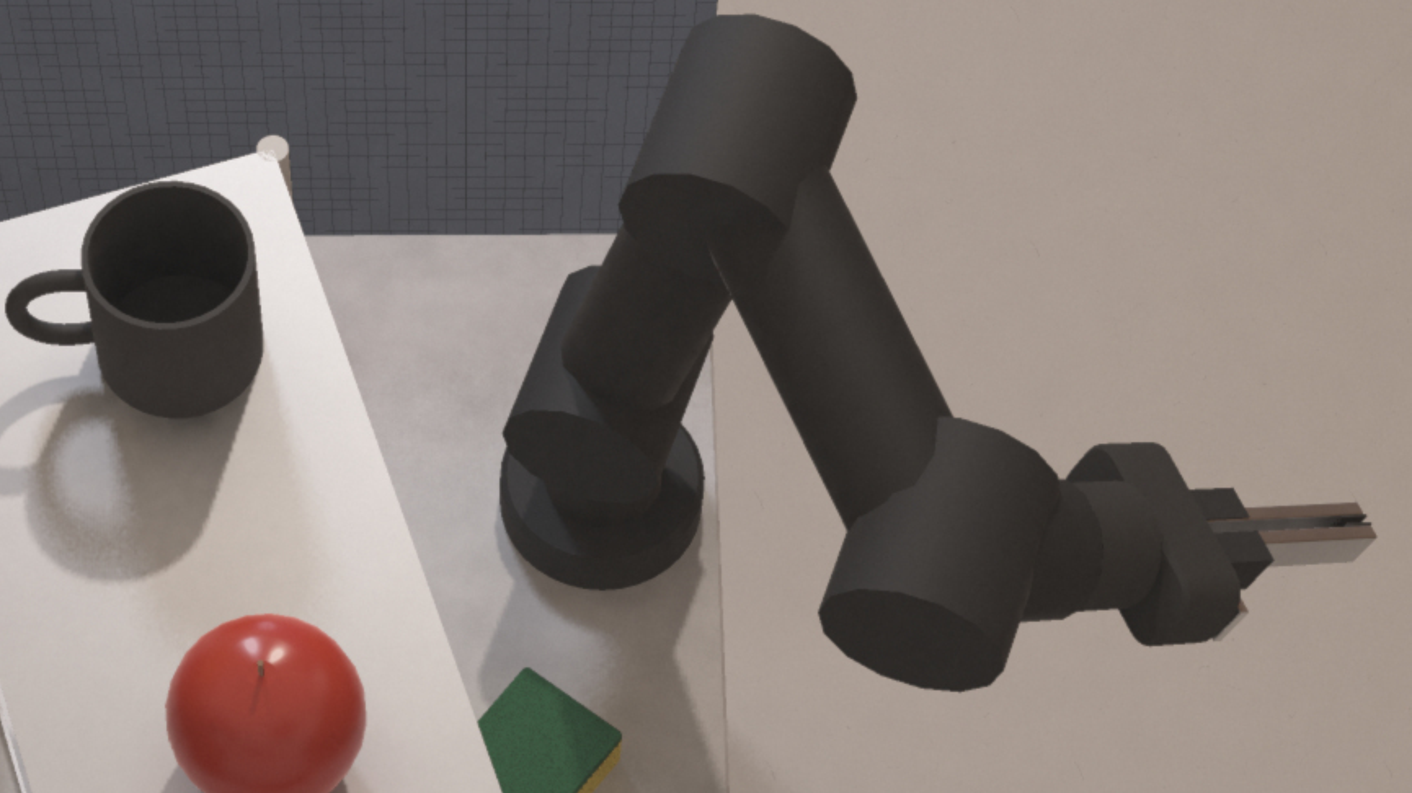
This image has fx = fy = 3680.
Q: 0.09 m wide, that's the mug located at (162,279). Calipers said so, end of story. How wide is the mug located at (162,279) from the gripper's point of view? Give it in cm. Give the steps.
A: Actual size ≈ 9.0 cm (from the question)
So the width is 9.0 cm.
